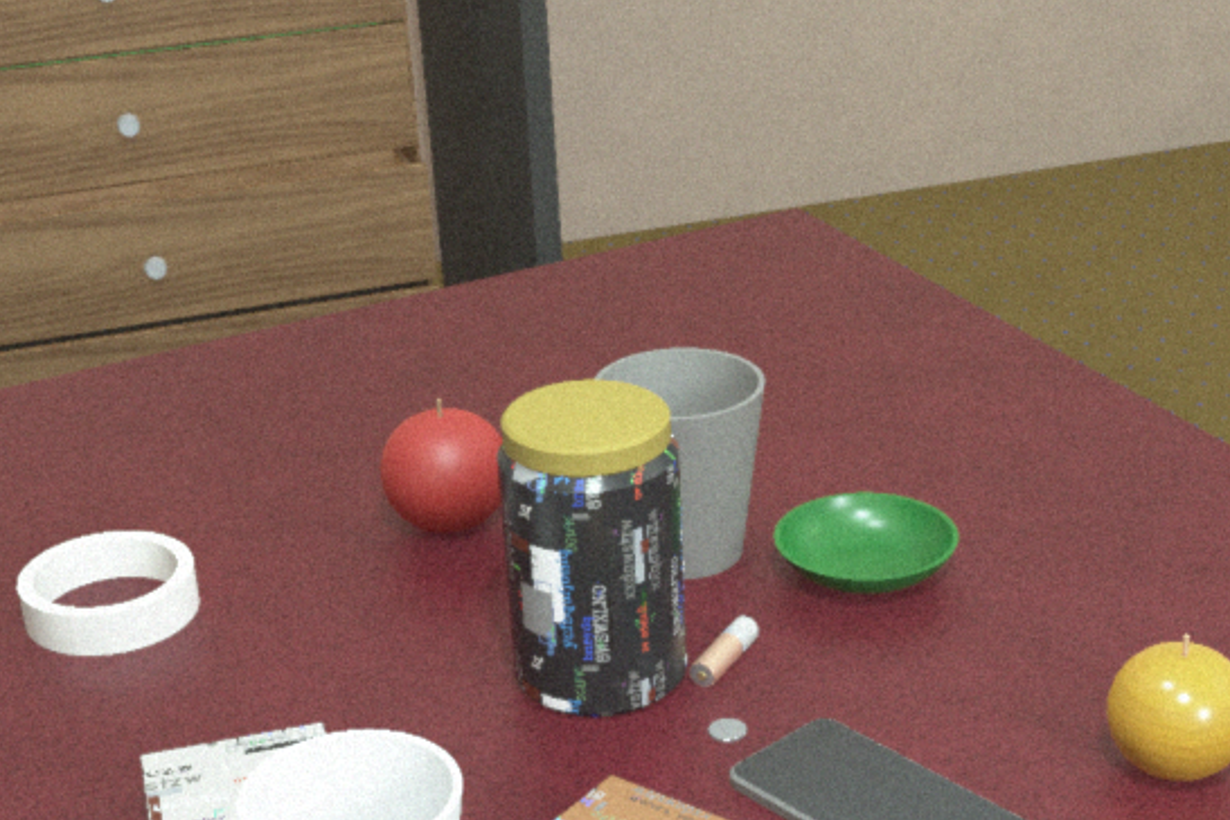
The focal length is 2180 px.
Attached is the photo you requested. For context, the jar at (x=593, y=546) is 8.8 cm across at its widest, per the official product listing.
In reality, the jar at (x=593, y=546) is 8.8 cm wide.
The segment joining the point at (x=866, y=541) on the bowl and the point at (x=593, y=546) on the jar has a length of 25.4 cm.
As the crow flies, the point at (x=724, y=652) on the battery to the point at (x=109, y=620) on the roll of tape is 33.8 cm.
